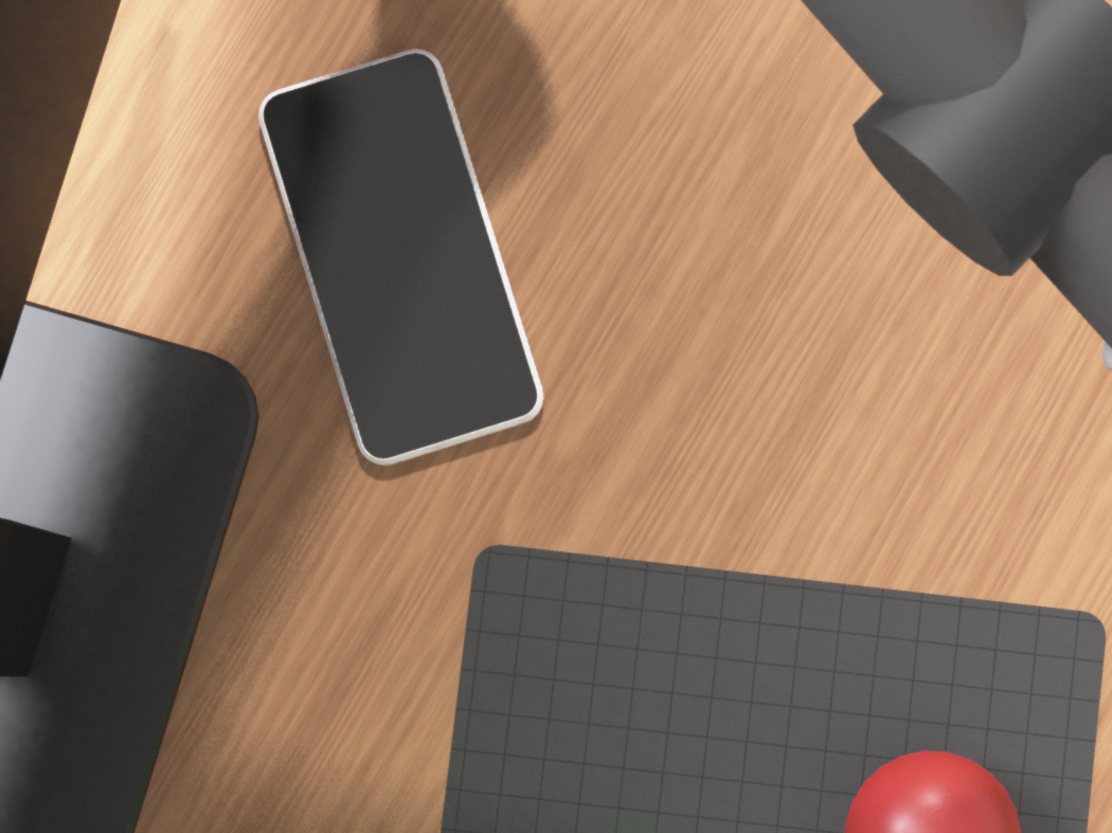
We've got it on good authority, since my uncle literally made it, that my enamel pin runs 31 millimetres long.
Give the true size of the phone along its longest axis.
153 millimetres
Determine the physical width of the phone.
74 millimetres
